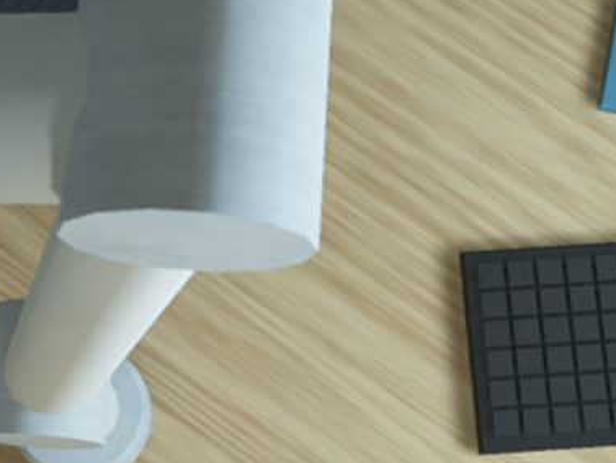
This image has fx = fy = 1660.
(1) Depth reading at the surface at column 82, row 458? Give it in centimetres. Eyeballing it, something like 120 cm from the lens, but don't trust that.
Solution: around 101.4 cm
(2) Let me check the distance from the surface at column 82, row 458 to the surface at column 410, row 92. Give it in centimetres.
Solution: around 32.5 cm
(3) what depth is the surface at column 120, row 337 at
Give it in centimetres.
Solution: around 62.8 cm
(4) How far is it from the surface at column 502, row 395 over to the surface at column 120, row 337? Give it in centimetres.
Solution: around 46.5 cm
